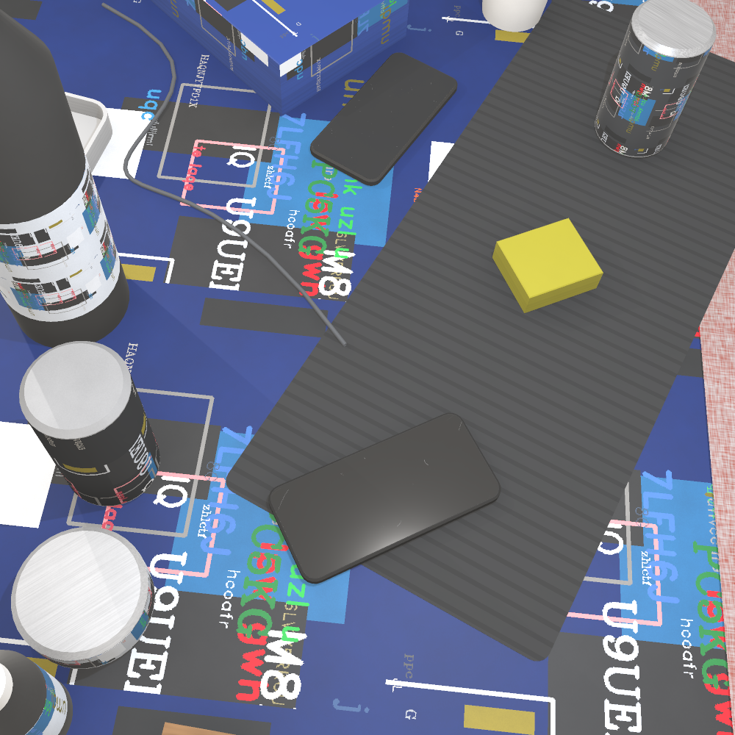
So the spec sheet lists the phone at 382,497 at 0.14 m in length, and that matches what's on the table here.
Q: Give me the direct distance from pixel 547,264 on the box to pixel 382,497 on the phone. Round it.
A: 0.21 m
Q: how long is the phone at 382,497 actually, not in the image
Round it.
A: 0.14 m
